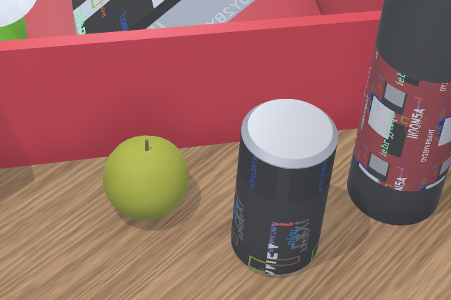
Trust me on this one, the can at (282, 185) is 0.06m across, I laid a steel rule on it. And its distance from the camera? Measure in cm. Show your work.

Actual size = 6.0 cm, as given
Opposite edges: (236, 180), (327, 193)
Size in the image = √((327 − 236)² + (193 − 180)²) = 92 px
Focal length ≈ 960 px
Depth = focal length × actual size ÷ size in the image = 960 × 6.0 ÷ 92 = 62.6 cm
